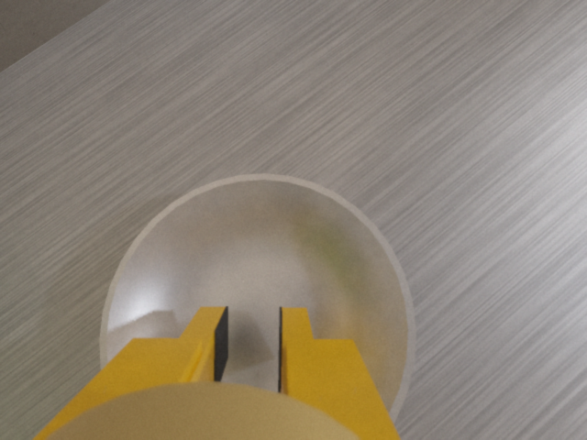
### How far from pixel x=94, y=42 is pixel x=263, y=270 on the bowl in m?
0.183 metres

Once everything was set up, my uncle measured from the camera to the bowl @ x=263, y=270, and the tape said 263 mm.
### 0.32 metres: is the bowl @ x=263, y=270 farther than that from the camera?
No

